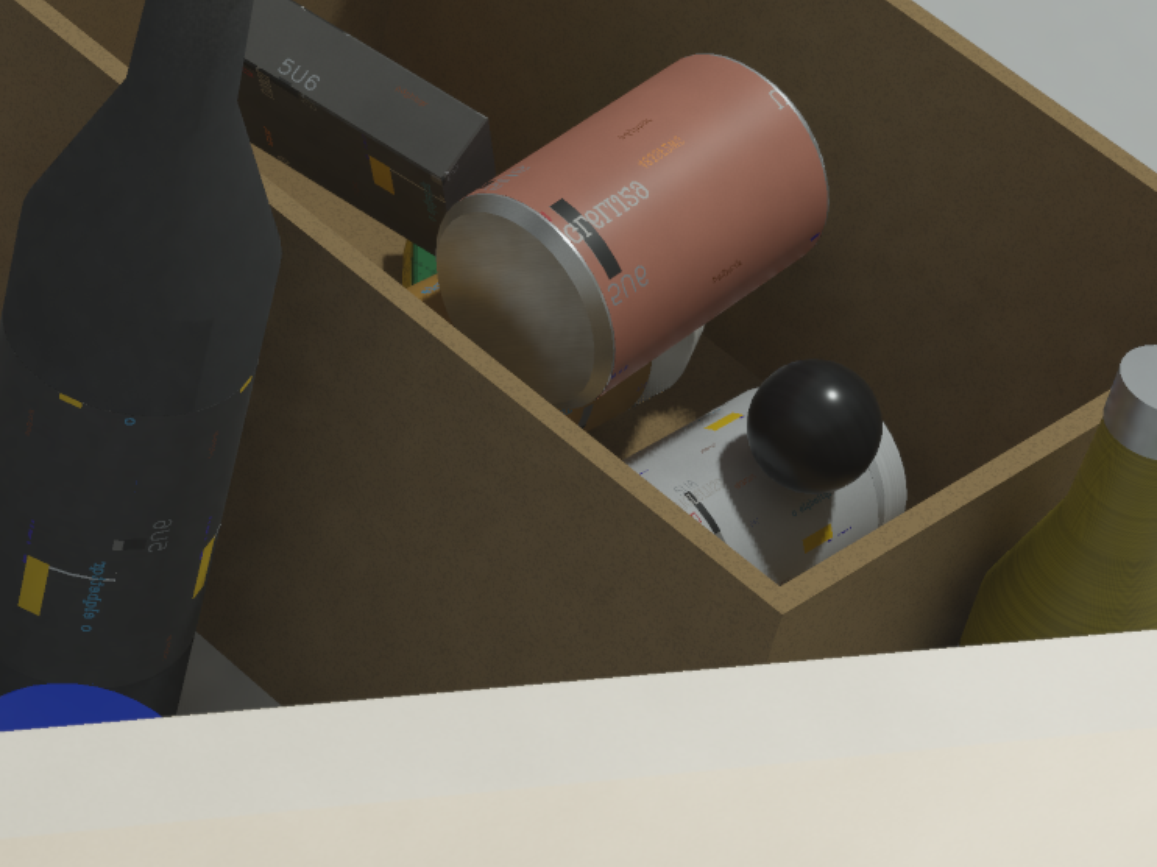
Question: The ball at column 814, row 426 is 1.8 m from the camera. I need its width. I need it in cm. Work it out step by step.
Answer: Distance from the camera ≈ 180.0 cm, as given
Endpoints: (747, 426), (881, 426)
Size in pixels = 881 - 747 = 134 px
Focal length ≈ 4800 px
Physical size = distance from the camera · size in pixels / focal length = 180.0 · 134 / 4800 = 5.0 cm
